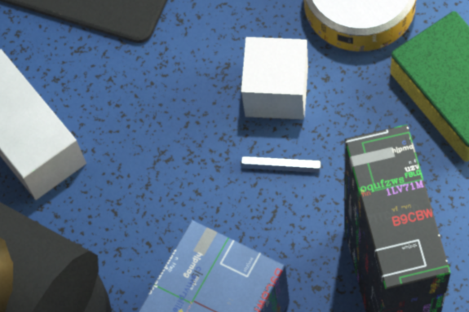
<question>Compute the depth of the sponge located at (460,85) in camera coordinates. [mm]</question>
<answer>1000 millimeters</answer>
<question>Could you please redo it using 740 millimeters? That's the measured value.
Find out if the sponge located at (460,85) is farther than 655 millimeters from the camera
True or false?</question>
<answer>True</answer>
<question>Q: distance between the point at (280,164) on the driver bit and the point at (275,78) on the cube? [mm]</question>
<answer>46 millimeters</answer>
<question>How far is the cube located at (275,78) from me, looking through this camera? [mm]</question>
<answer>731 millimeters</answer>
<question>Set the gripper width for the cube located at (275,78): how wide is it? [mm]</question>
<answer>33 millimeters</answer>
